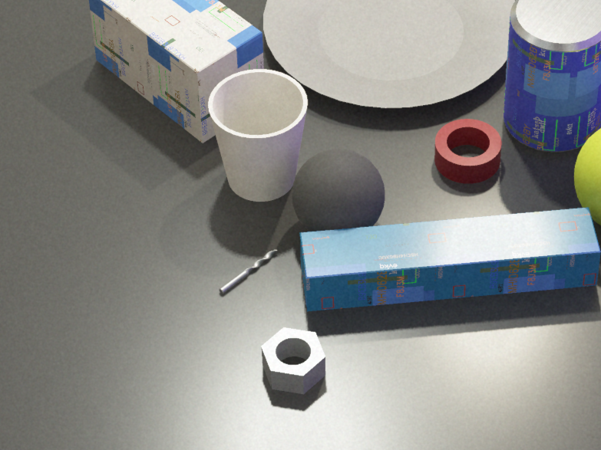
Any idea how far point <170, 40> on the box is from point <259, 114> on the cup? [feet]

approx. 0.3 feet

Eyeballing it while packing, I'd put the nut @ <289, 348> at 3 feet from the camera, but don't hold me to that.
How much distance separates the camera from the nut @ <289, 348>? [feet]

approx. 4.8 feet

